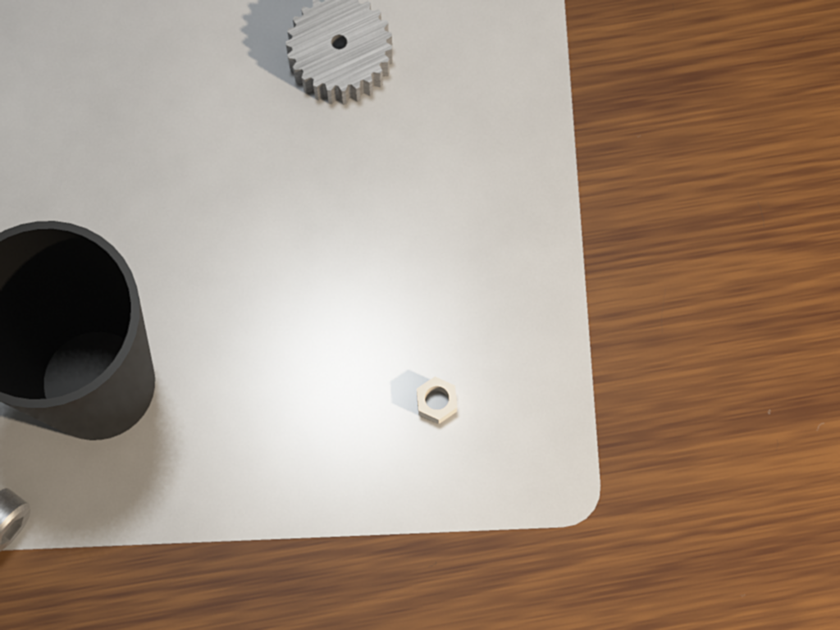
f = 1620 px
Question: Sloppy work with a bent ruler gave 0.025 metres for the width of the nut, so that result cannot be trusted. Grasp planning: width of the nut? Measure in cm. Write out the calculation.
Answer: Distance from the camera ≈ 66.8 cm
Edge pixels: (418, 401), (455, 398)
Apparent size = √((455 − 418)² + (401 − 398)²) = 37 px
Real size = distance from the camera × apparent size ÷ focal length = 66.8 × 37 ÷ 1620 = 1.5 cm
